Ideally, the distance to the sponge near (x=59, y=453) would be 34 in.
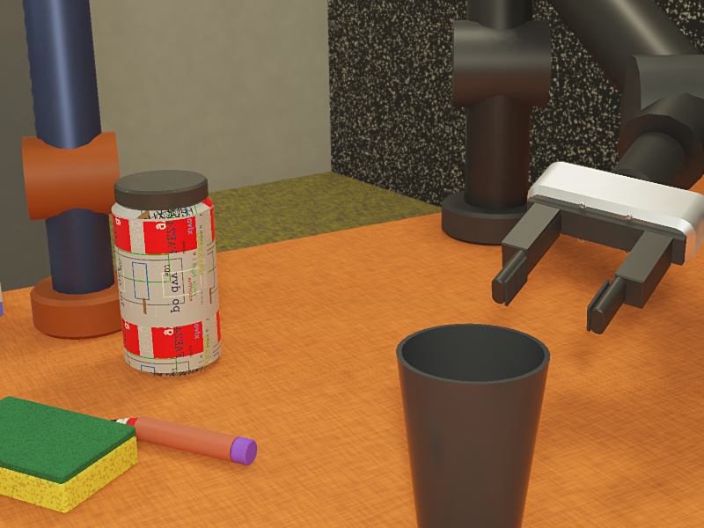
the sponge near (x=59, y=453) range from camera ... 26 in
